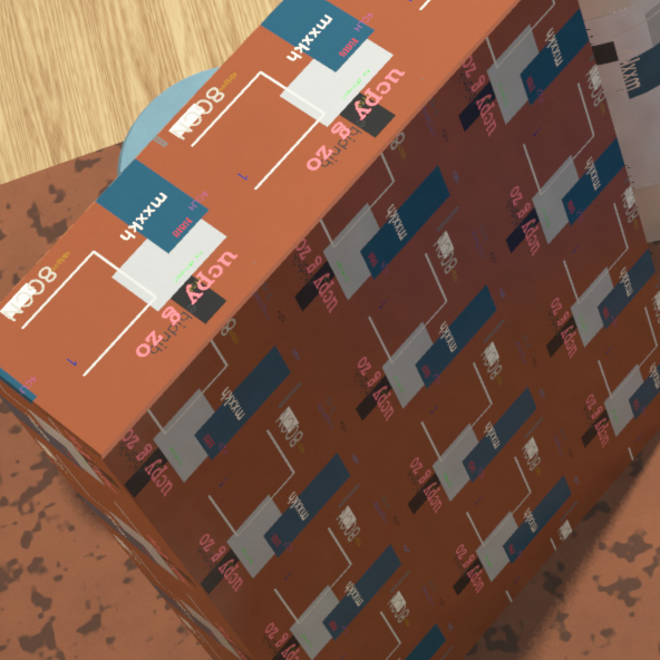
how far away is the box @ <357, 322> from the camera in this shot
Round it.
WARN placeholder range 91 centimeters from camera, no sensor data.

approx. 72 centimeters

